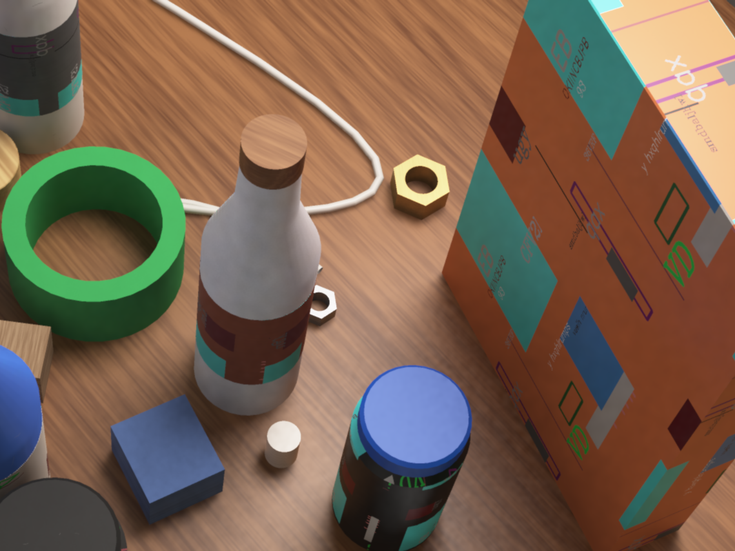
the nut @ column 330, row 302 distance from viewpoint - 953 mm
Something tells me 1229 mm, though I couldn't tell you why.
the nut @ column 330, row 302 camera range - 953 mm
